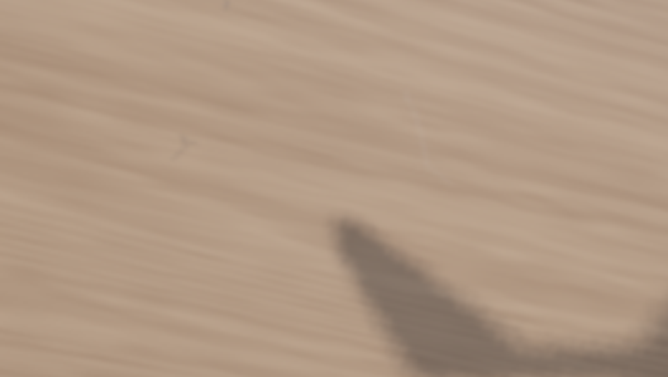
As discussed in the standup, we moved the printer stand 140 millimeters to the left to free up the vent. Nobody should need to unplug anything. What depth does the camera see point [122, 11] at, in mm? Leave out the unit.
188
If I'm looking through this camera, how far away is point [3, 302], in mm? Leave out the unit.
234
